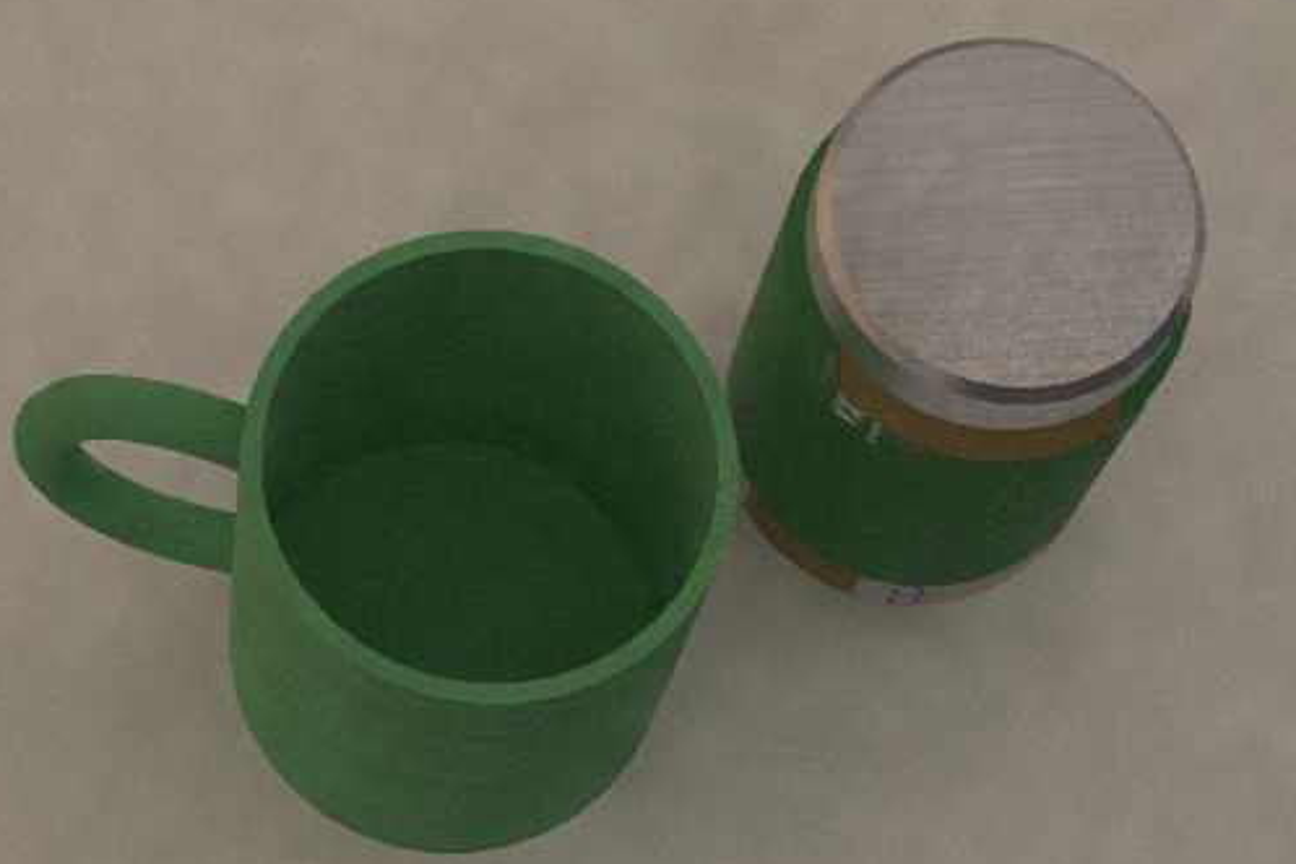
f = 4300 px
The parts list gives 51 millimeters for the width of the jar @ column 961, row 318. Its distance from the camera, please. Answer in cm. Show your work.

Real span ≈ 5.1 cm (your figure)
Edge pixels: (773, 250), (1150, 395)
Span in pixels = √((1150 - 773)² + (395 - 250)²) = 404 px
Depth = focal length · real span / span in pixels = 4300 · 5.1 / 404 = 54.3 cm
